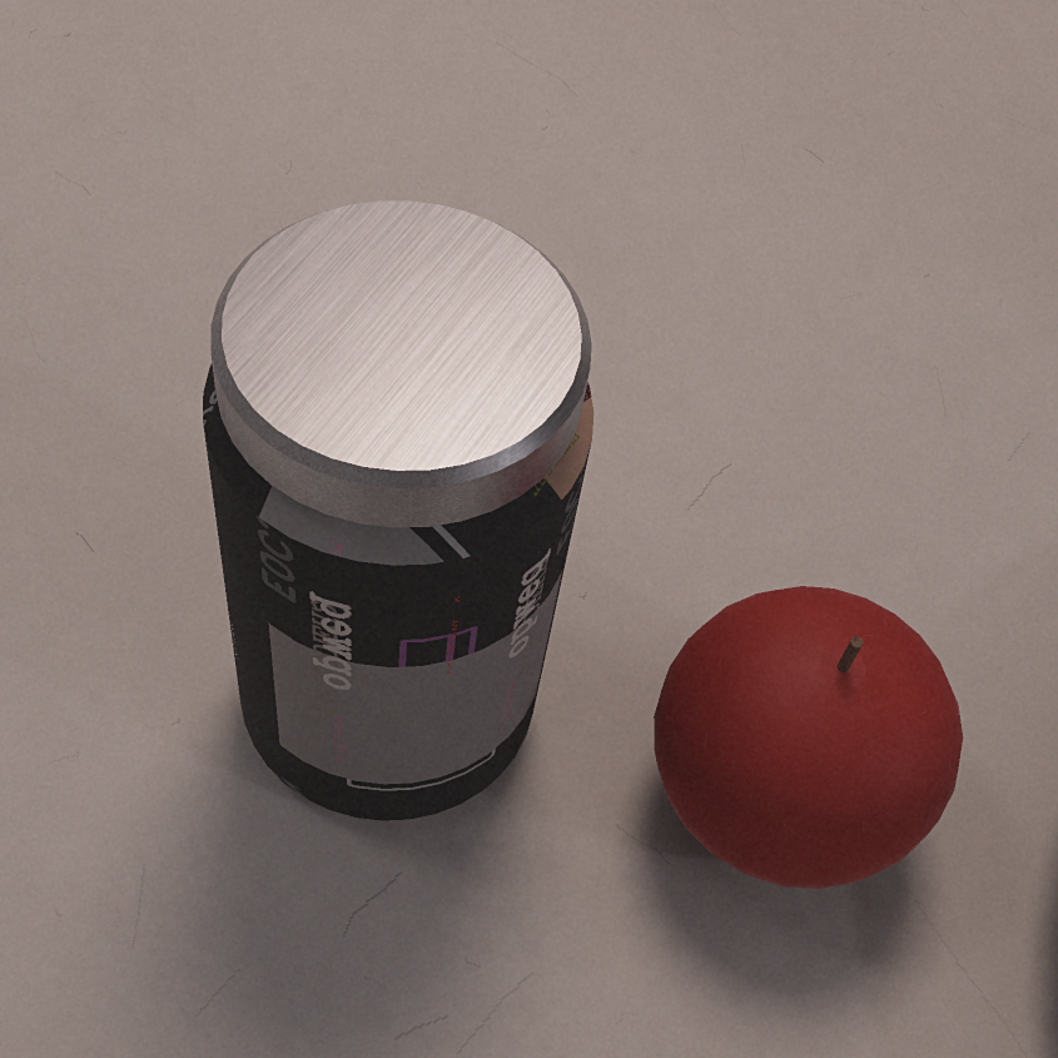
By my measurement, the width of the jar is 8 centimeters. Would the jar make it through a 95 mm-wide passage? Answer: Yes.
